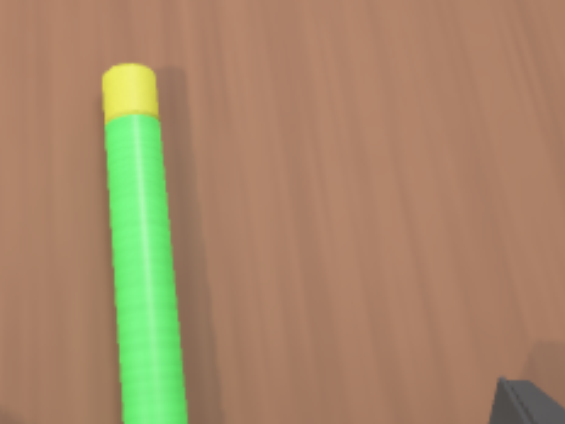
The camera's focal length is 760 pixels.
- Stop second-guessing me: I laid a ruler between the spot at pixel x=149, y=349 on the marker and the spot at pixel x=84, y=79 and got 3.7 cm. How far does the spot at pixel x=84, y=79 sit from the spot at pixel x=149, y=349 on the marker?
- It comes to 3.7 cm.
